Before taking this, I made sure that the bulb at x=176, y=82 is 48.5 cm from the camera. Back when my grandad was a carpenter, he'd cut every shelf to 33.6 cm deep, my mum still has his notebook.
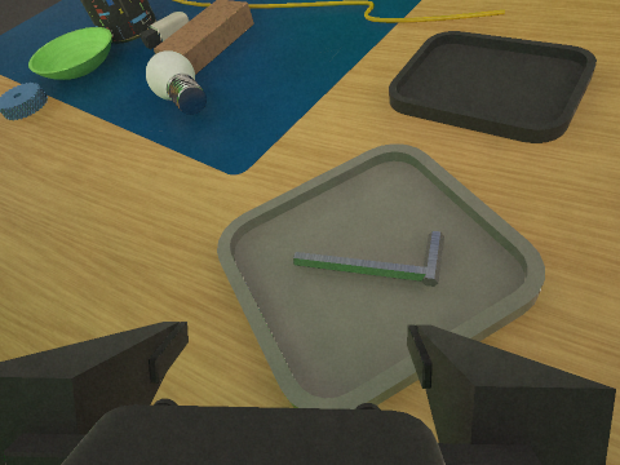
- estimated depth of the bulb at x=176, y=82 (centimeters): 48.5
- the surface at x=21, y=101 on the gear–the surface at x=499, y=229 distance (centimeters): 59.1
